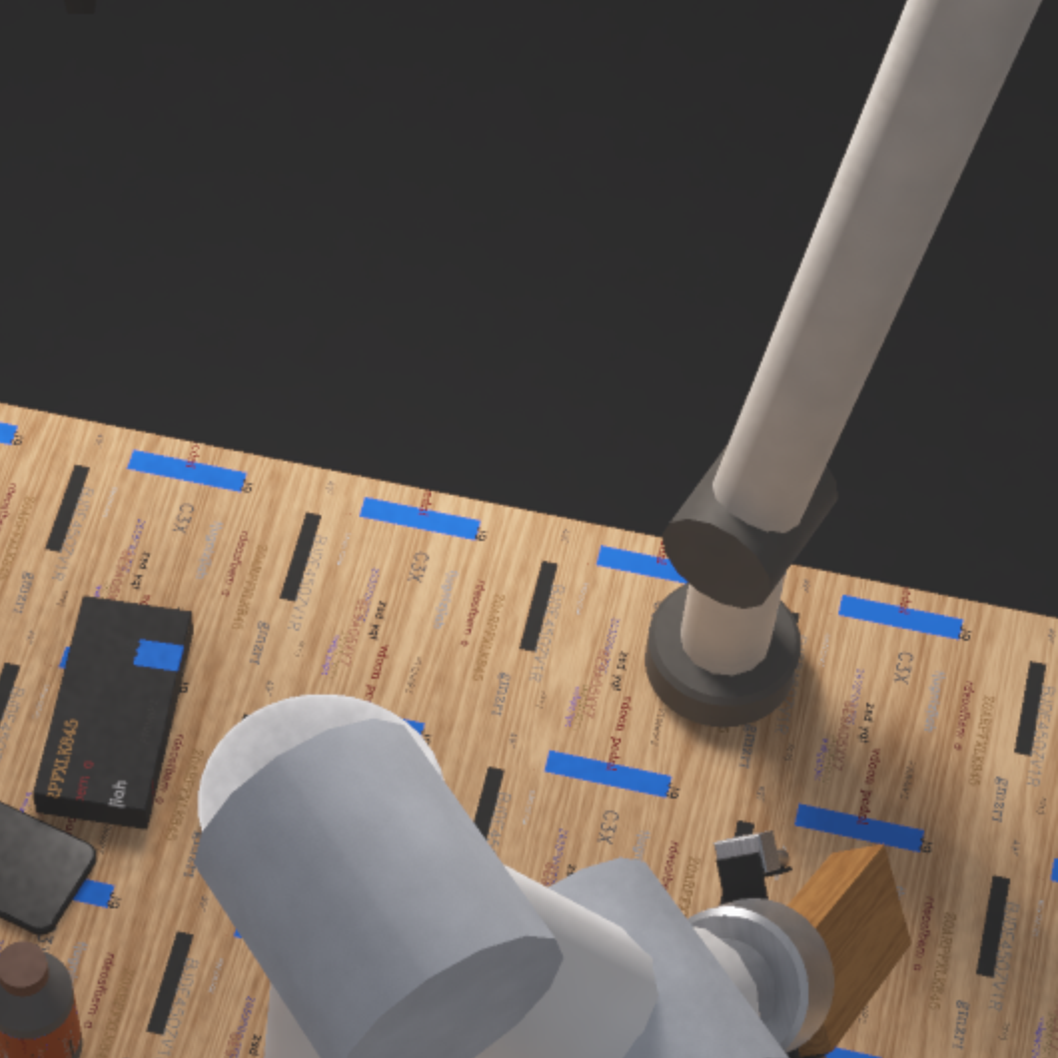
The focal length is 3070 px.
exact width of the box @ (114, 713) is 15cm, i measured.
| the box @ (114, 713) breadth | 15cm |
